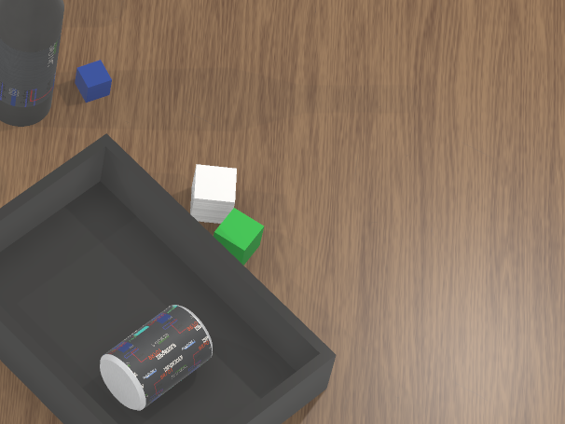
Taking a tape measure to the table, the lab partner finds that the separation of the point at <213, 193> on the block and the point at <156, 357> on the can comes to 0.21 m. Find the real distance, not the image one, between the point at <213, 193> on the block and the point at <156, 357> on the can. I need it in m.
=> Going straight from the point at <213, 193> on the block to the point at <156, 357> on the can covers 0.21 m.
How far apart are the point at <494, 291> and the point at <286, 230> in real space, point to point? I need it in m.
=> The vector from the point at <494, 291> to the point at <286, 230> has a length of 0.21 m.
